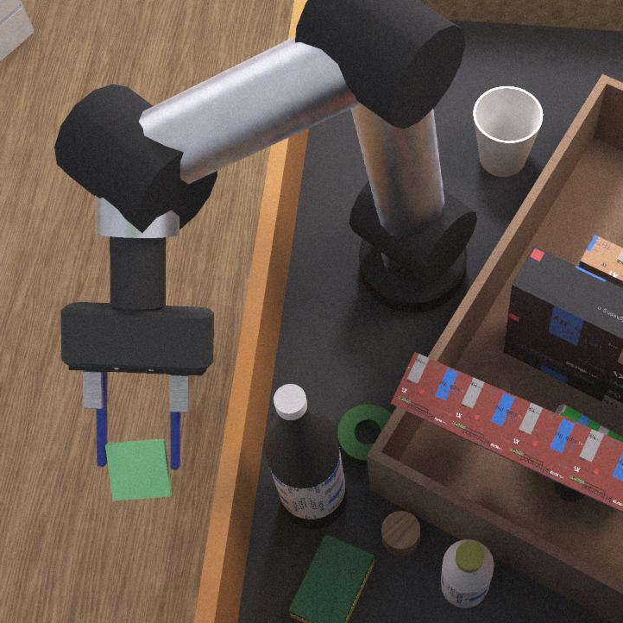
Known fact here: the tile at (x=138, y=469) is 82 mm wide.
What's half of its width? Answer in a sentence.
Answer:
That comes to 41 mm.
